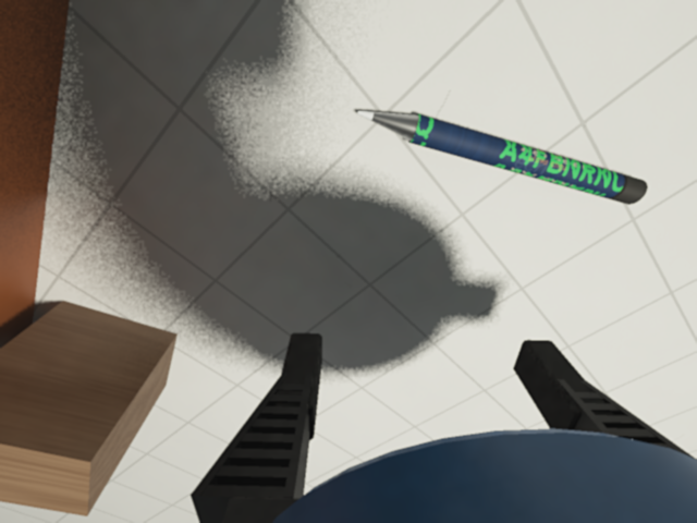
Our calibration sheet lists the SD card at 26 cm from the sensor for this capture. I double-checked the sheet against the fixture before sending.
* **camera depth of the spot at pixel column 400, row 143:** 10 cm
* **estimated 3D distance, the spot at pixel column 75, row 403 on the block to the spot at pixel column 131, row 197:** 7 cm
